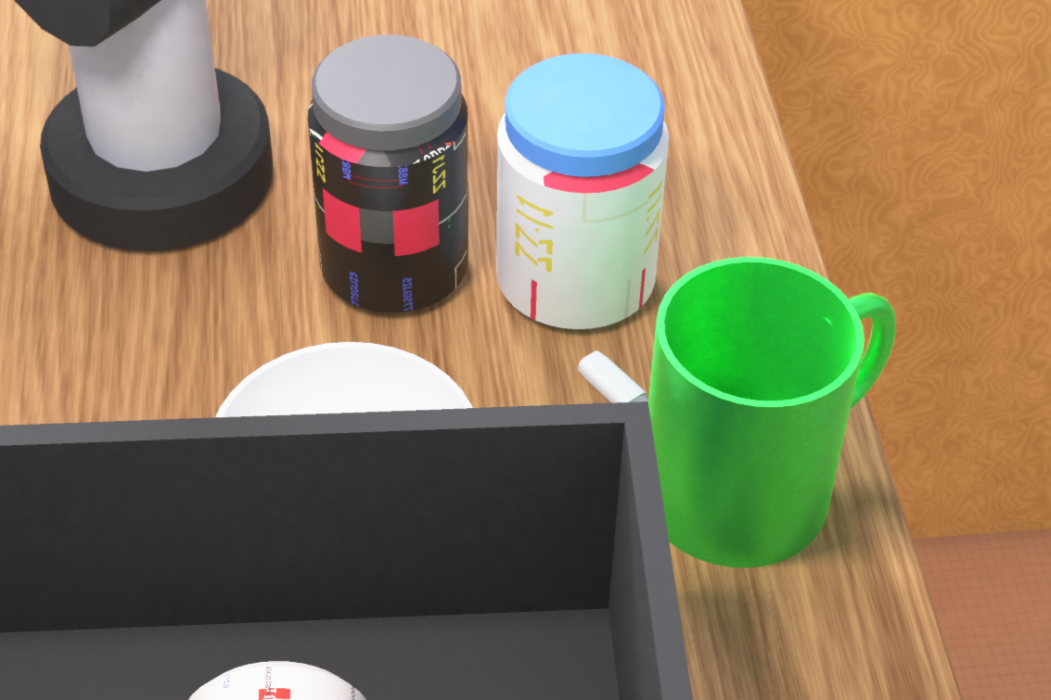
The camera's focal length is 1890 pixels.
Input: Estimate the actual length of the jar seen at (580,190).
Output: 12.6 cm
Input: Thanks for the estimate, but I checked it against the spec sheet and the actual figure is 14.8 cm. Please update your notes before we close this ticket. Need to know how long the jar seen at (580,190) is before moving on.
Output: 14.8 cm
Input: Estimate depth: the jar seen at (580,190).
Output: 95.6 cm
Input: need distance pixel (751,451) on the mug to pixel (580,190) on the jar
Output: 17.2 cm
